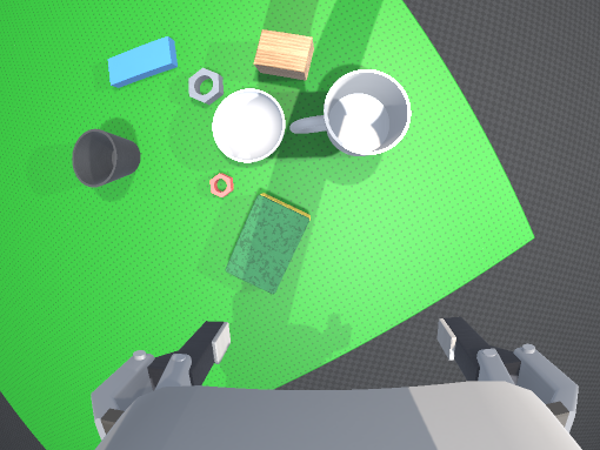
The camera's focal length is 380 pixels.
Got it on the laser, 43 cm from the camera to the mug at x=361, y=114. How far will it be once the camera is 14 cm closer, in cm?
29 cm

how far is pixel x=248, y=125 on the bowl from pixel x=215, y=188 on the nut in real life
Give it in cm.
8.7 cm

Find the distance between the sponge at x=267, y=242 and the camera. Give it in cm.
43.9 cm

